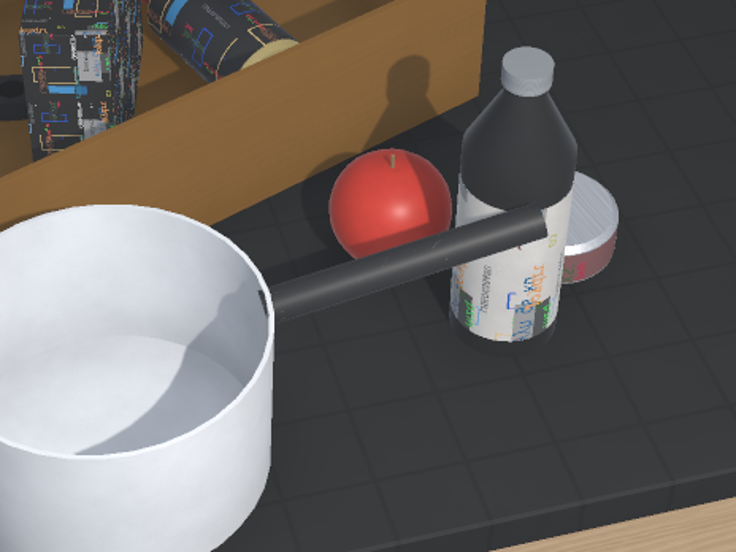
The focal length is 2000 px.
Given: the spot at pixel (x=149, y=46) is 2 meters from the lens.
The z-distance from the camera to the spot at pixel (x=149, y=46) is 2 meters.
